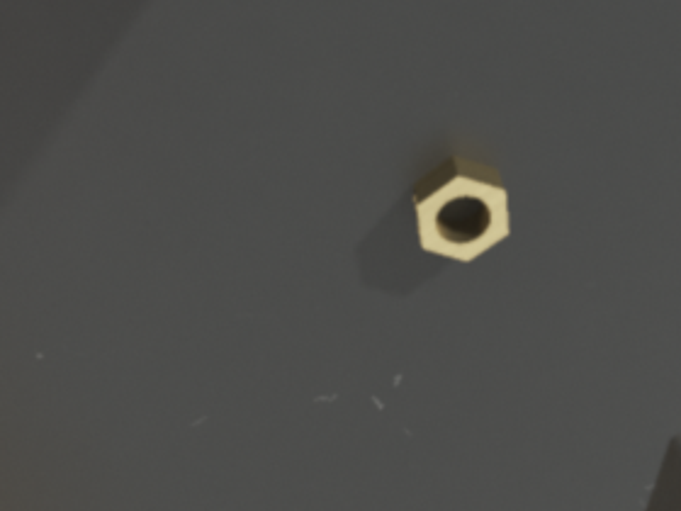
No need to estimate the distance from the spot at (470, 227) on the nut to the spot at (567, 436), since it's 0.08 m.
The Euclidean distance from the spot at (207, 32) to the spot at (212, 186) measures 0.04 m.
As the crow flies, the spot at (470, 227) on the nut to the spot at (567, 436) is 0.08 m.
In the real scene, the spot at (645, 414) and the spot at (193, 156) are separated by 0.14 m, point to point.
